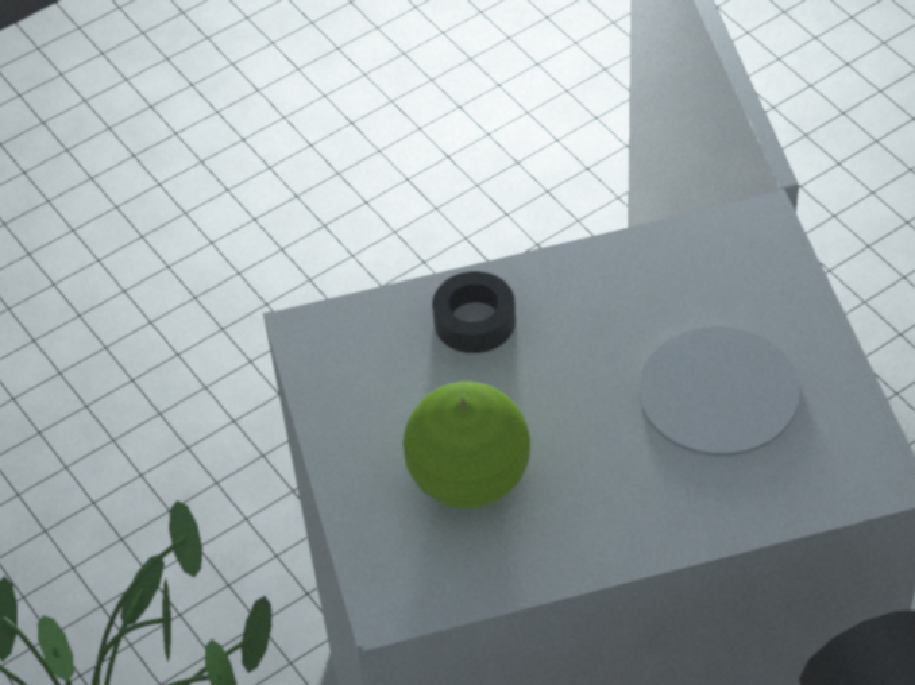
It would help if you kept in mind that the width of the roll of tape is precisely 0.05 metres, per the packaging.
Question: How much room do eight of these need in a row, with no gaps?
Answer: 0.4 metres.

